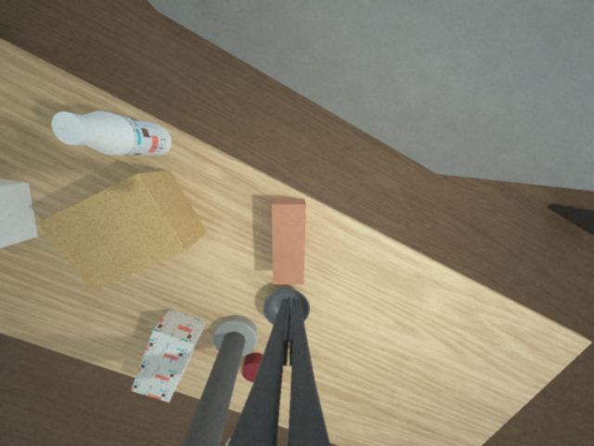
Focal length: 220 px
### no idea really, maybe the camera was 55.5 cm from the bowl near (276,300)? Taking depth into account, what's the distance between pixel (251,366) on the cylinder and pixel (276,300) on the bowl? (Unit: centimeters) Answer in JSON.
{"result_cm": 15.1}

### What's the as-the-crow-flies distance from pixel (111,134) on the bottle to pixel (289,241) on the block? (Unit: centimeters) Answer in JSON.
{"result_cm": 25.4}

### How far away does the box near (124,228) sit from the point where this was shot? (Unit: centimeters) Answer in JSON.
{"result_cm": 30.8}

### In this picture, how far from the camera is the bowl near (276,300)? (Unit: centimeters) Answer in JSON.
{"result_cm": 43.7}

